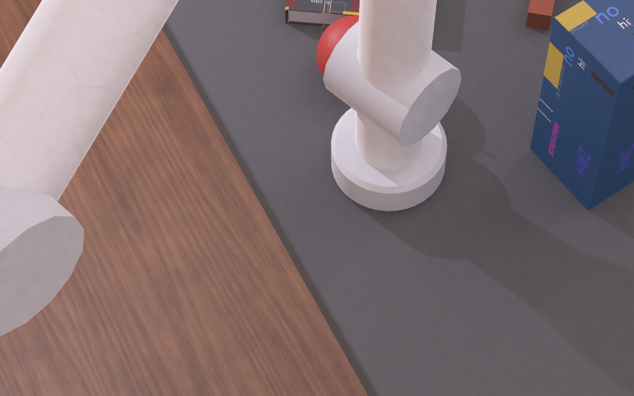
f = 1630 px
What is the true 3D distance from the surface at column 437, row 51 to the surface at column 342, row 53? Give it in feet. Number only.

0.7

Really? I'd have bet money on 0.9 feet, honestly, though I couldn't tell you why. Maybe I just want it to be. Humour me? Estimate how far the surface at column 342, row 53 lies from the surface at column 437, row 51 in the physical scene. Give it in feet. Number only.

0.7

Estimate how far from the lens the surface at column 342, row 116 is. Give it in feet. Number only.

4.3

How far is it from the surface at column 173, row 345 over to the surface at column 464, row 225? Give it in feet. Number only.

2.9

